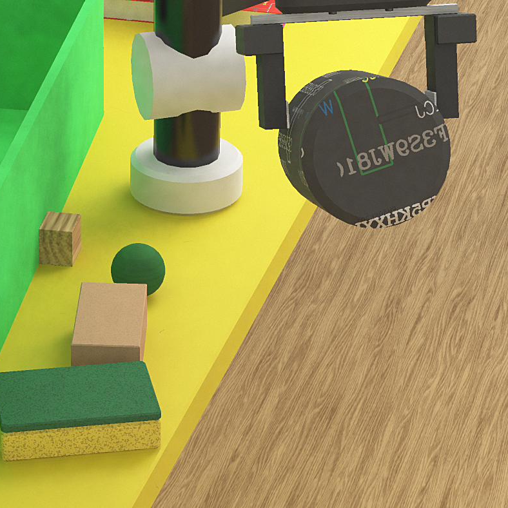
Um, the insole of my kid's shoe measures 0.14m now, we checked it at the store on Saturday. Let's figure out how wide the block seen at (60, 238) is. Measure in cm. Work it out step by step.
Depth ≈ 160.4 cm
Opposite edges: (39, 239), (80, 239)
Apparent size = 80 - 39 = 41 px
Focal length ≈ 2140 px
True size = depth * apparent size / focal length = 160.4 * 41 / 2140 = 3.1 cm
